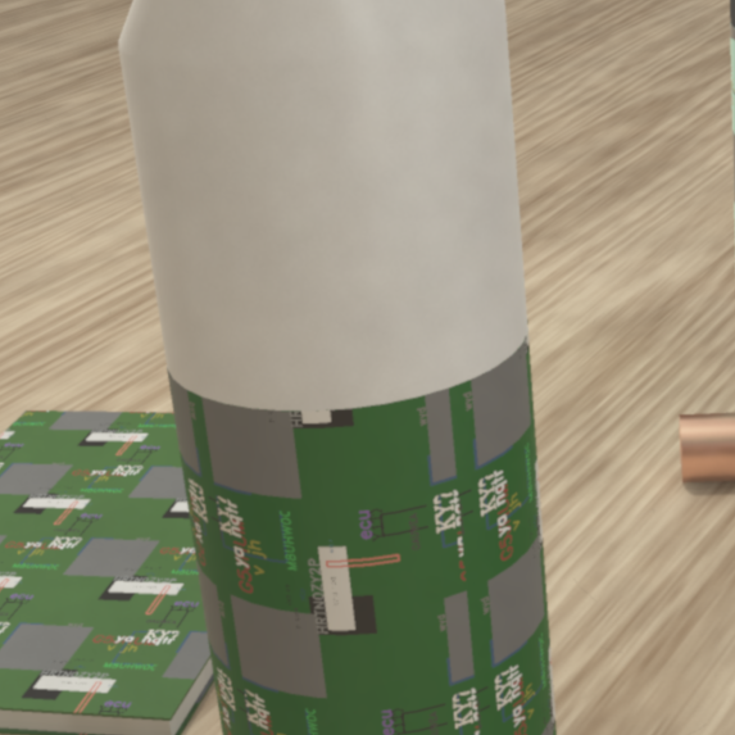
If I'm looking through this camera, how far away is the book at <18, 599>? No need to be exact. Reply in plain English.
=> Maybe 62 cm.
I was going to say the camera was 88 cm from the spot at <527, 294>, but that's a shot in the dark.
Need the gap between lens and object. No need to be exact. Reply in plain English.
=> I'd estimate 90 cm.
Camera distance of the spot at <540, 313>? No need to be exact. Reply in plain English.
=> It's about 87 cm away.
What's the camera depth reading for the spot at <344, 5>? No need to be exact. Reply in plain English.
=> I'd say 36 cm.
